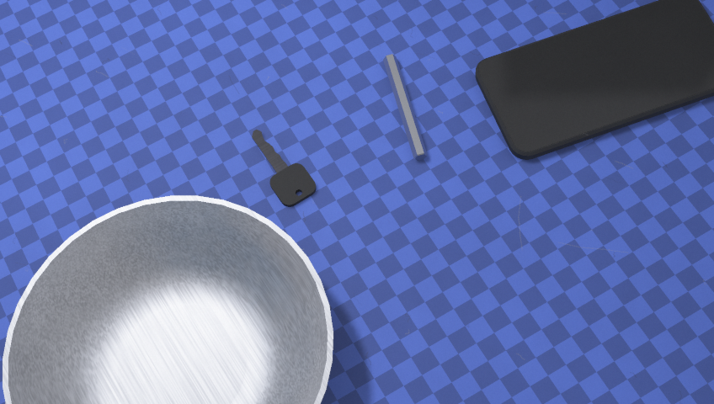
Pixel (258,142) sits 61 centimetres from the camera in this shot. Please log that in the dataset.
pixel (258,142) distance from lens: 61 centimetres
